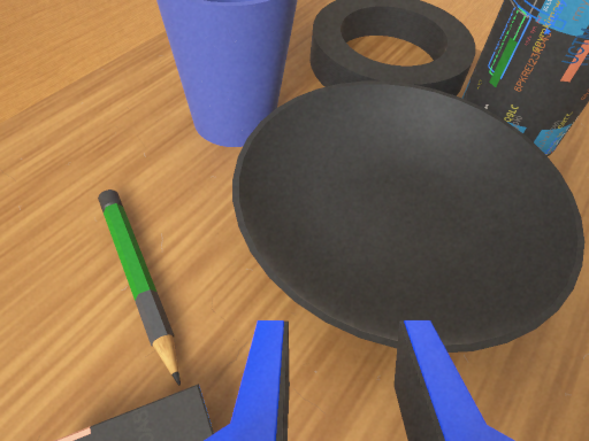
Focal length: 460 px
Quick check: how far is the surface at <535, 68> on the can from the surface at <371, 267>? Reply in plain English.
Straight-line distance, the surface at <535, 68> on the can to the surface at <371, 267>: 5.2 in.

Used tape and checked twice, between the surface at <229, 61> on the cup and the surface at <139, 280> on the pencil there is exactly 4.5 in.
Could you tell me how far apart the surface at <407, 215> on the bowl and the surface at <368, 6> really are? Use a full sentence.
The direct distance between the surface at <407, 215> on the bowl and the surface at <368, 6> works out to 7.3 in.

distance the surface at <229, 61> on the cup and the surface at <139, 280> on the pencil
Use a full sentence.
Taking depth into account, the surface at <229, 61> on the cup and the surface at <139, 280> on the pencil are 4.5 in apart.

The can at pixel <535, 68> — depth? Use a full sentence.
The camera is separated from the can at pixel <535, 68> by 9.4 in.

